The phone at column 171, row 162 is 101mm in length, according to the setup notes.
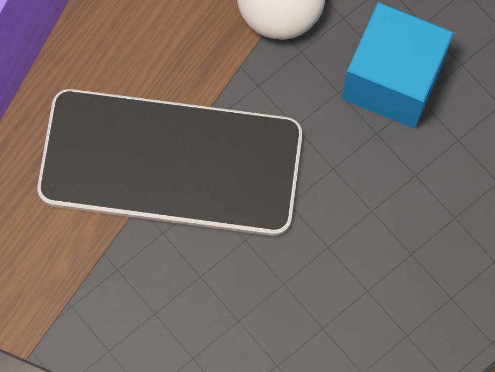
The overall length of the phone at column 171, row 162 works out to 101mm.
